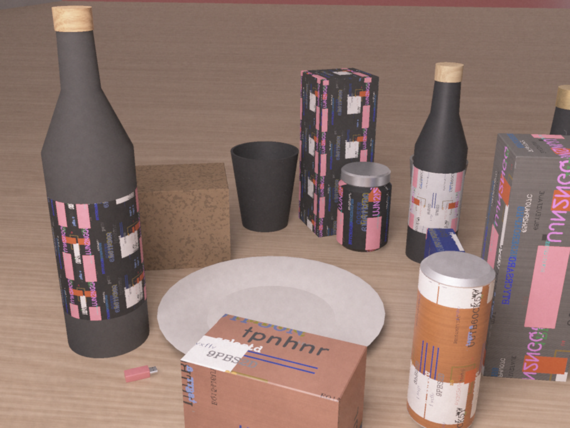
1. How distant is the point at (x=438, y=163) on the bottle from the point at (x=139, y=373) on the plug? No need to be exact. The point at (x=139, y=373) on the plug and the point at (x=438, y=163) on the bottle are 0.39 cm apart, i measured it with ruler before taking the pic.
0.39 cm can't be right. It looks like about 0.39 m.
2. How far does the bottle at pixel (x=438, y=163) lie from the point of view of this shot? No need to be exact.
Roughly 0.7 m from the viewpoint.
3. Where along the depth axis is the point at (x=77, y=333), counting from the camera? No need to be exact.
Roughly 0.57 m.
